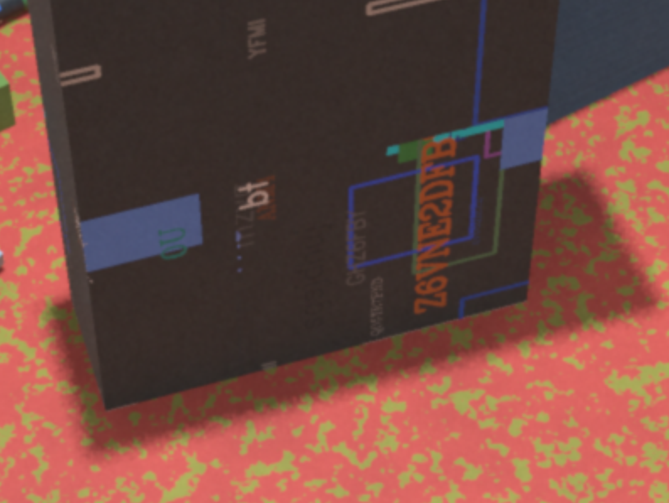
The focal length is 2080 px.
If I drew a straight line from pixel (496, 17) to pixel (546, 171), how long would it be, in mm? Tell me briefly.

186 millimeters or so.

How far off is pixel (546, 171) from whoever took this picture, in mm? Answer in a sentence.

The camera is 885 millimeters from pixel (546, 171).

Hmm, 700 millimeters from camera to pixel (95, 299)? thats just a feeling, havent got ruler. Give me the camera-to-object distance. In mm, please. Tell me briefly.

Estimated at 751 millimeters.

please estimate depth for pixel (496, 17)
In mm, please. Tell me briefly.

Roughly 708 millimeters.

